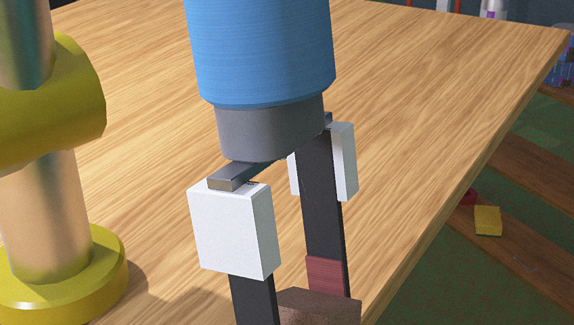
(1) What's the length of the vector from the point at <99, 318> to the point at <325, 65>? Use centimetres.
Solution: A straight line from the point at <99, 318> to the point at <325, 65> would be 39.3 centimeters long.
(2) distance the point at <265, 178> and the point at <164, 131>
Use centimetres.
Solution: A string stretched from the point at <265, 178> to the point at <164, 131> would measure 18.8 centimeters.
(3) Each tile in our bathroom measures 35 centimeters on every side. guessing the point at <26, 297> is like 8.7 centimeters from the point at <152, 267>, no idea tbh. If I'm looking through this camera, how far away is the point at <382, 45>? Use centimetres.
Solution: The z-distance from the camera to the point at <382, 45> is 117.8 centimeters.
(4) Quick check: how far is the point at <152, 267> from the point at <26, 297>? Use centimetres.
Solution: From the point at <152, 267> to the point at <26, 297> it is 12.5 centimeters.
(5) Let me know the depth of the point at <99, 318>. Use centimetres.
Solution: The camera sees the point at <99, 318> at a depth of 59.8 centimeters.
